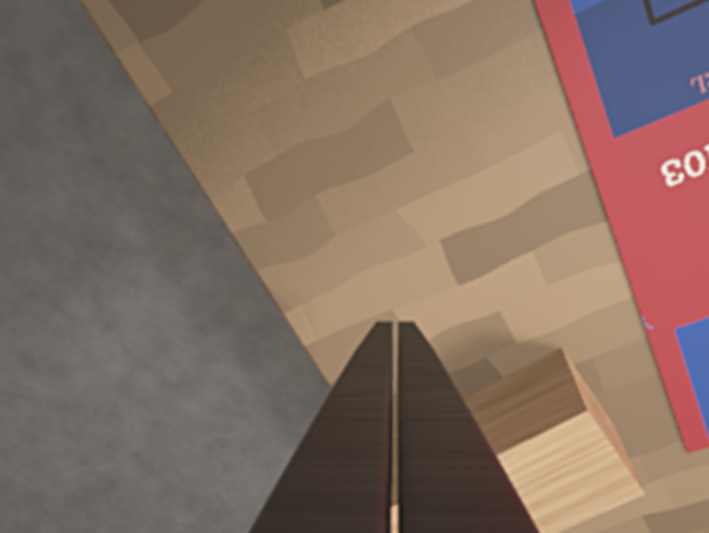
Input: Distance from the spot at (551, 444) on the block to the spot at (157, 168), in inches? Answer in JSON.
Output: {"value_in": 38.3}
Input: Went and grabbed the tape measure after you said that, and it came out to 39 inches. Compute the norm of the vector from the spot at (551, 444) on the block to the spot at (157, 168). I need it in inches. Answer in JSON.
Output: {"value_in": 39}
